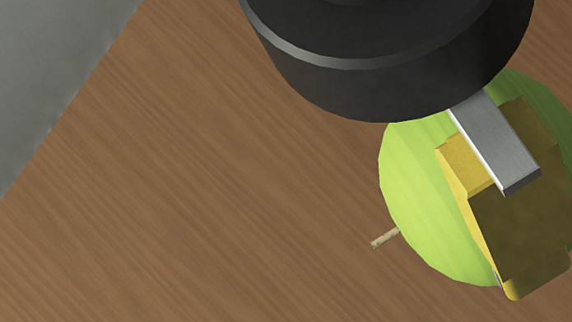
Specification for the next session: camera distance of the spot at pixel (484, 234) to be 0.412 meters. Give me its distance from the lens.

0.46 meters.

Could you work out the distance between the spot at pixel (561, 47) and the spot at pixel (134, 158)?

0.45 meters.

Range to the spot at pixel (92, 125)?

1.726 meters.

